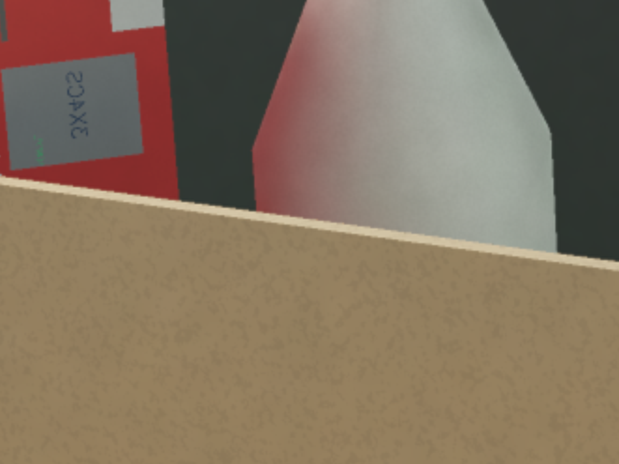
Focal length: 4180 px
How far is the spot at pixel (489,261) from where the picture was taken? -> 87.1 centimetres.
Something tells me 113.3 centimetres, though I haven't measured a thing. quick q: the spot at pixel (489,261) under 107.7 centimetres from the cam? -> Yes.
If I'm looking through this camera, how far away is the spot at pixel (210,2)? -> 147.6 centimetres.
